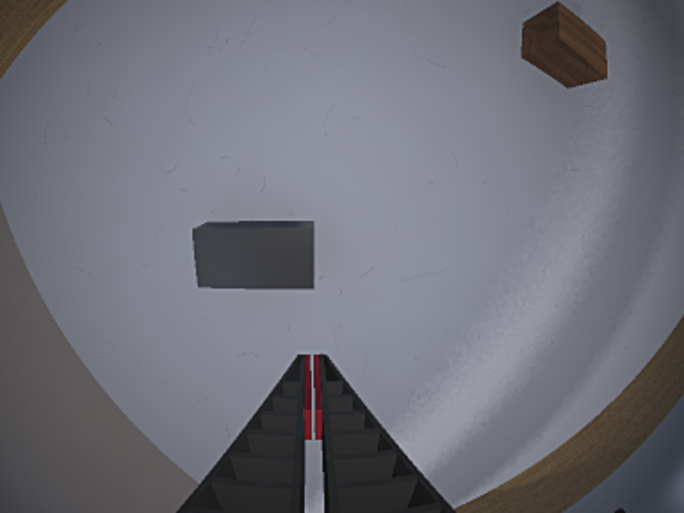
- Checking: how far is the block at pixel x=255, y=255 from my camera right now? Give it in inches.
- 4.5 inches
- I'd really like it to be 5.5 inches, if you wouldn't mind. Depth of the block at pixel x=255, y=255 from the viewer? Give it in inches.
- 4.5 inches
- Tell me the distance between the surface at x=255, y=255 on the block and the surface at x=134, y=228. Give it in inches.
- 2.8 inches
